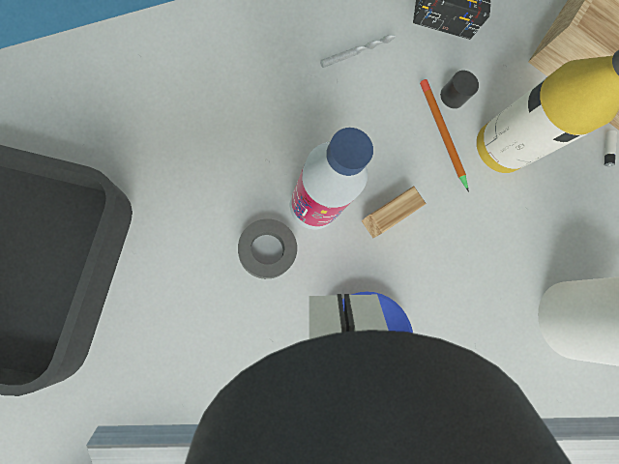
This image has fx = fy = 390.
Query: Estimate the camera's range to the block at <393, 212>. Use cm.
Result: 38.4
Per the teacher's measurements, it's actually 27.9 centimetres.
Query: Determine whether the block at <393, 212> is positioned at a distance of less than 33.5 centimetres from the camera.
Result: Yep.
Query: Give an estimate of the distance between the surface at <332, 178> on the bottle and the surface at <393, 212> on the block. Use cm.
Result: 9.1
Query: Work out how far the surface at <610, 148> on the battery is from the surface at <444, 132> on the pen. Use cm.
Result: 15.6
